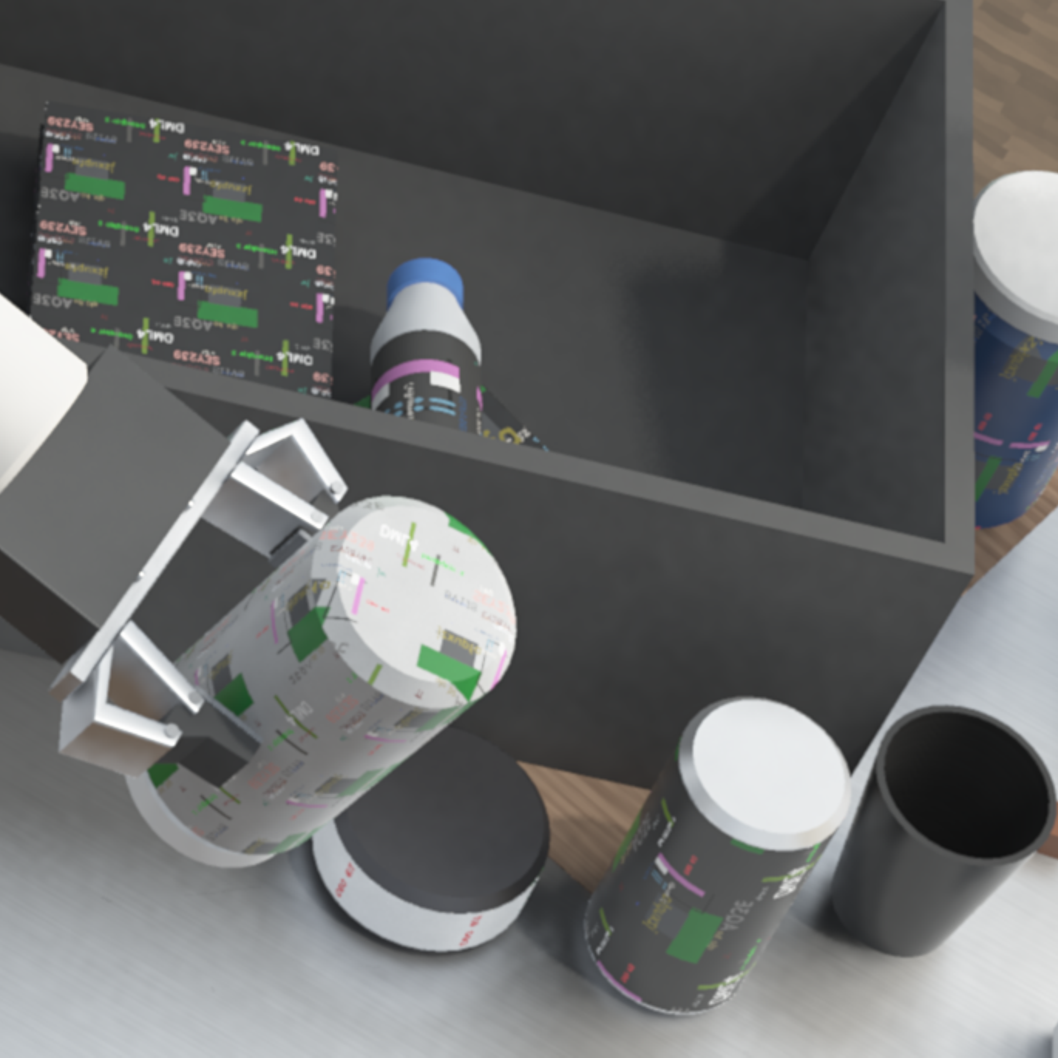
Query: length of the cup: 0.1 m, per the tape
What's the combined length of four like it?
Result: 0.4 m.
